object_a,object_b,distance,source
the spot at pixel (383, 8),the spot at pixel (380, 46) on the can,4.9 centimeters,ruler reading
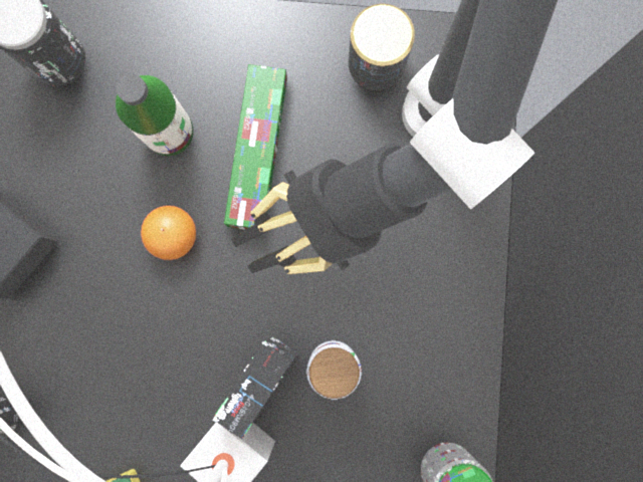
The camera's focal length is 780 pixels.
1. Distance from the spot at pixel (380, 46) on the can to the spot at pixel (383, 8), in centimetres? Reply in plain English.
I get 4.9 centimeters.
